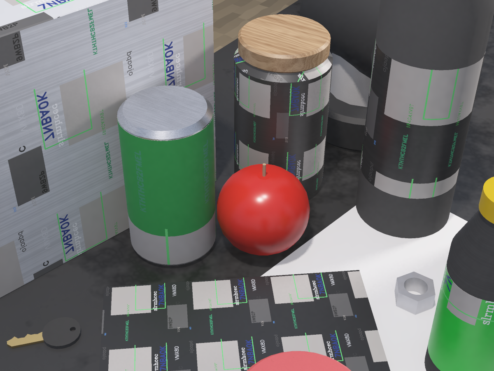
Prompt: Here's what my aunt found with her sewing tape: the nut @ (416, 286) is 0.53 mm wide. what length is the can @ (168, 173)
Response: 132 mm.

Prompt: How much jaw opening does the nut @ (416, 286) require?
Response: It looks closer to 28 mm, so I'd double-check that 0.53 mm.

